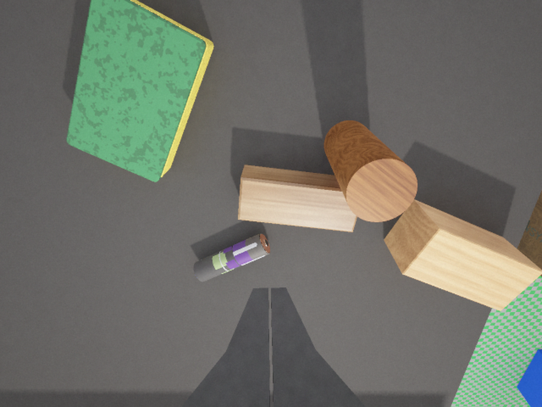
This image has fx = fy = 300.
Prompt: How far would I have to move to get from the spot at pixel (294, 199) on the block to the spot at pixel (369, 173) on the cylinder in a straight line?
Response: around 7 cm

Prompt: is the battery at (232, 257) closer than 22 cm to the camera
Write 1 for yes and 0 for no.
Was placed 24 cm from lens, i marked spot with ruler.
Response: 0

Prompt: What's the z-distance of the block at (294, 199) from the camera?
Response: around 20 cm

